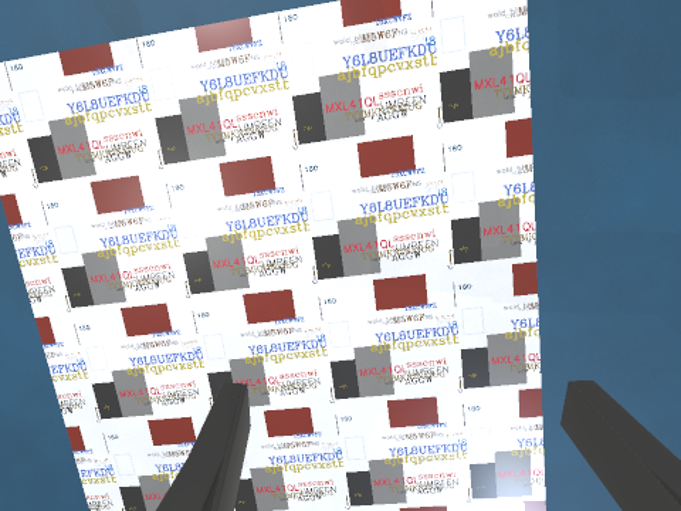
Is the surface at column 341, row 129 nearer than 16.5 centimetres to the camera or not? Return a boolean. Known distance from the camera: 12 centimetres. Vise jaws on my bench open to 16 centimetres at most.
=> true
